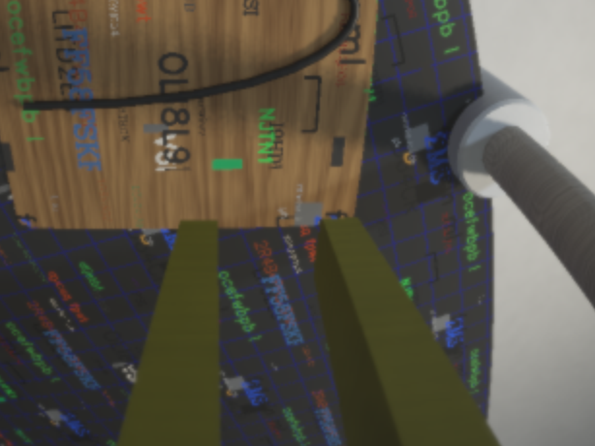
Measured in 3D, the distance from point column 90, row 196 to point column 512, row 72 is 1094 mm.
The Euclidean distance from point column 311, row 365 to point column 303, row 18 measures 356 mm.
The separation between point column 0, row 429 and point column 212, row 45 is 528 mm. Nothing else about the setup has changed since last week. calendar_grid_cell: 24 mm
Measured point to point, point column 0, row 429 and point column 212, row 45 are 528 mm apart.
